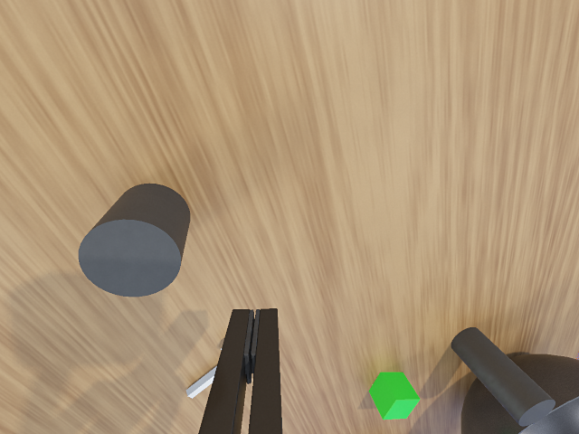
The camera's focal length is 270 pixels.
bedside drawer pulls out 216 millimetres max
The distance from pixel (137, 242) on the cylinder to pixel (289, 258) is 91 millimetres.
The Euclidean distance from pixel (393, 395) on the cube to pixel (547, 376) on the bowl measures 134 millimetres.
